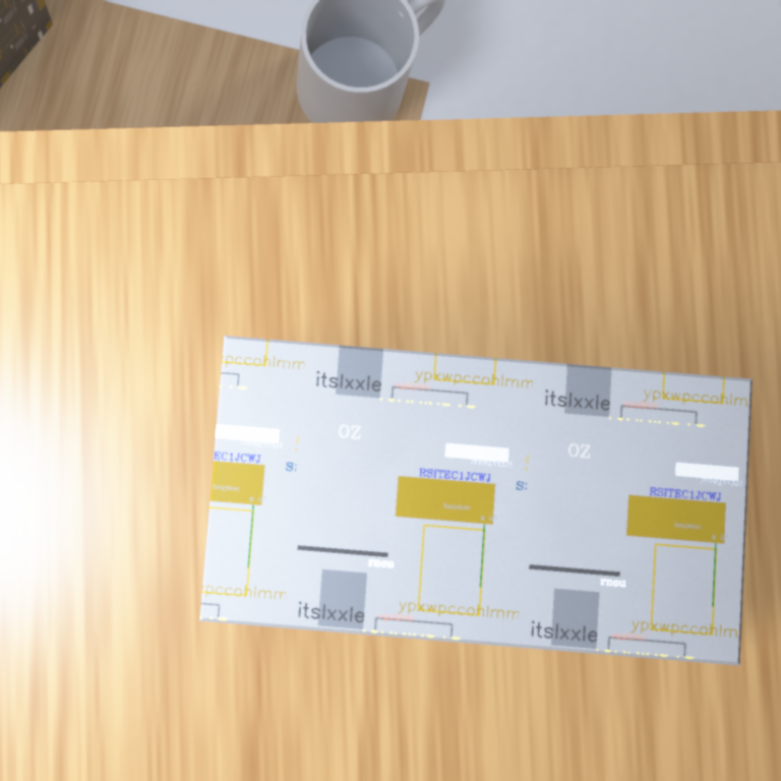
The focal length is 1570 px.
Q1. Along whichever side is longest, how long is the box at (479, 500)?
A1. The span of the box at (479, 500) along its longest direction is 130 millimeters.

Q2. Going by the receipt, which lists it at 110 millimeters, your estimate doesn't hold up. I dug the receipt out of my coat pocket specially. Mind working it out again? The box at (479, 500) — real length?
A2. The overall length of the box at (479, 500) works out to 110 millimeters.

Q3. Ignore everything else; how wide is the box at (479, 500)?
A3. The physical width of the box at (479, 500) comes out to 59 millimeters.

